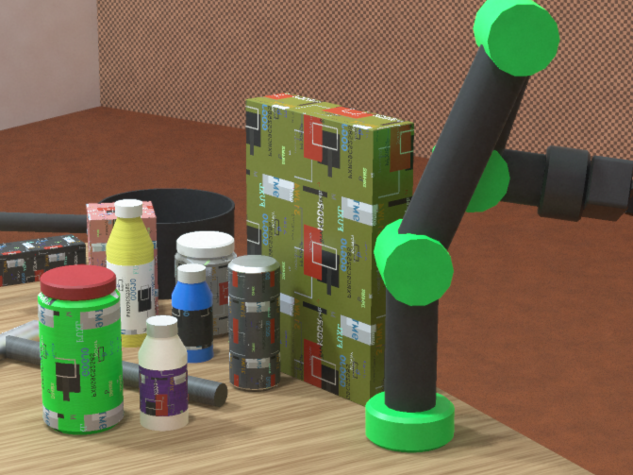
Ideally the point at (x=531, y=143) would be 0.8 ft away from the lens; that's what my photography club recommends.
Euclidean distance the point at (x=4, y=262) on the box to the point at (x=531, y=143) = 10.9 ft
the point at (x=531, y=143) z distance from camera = 17.3 ft
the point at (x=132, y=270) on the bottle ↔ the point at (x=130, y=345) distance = 0.3 ft
